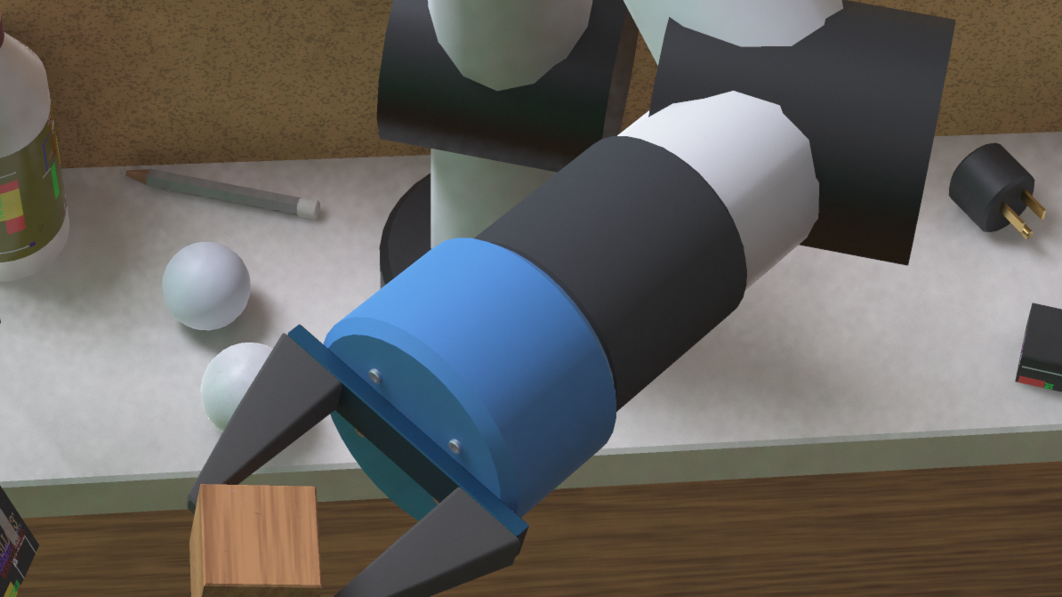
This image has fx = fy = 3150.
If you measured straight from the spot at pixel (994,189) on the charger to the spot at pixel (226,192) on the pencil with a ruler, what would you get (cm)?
~35.3 centimetres.
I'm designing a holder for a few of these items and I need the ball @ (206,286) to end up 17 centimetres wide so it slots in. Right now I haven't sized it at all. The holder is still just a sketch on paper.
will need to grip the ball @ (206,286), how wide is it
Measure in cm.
~3.9 centimetres.
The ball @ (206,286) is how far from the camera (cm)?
~139.7 centimetres.
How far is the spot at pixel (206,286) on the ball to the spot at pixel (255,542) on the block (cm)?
~48.1 centimetres.
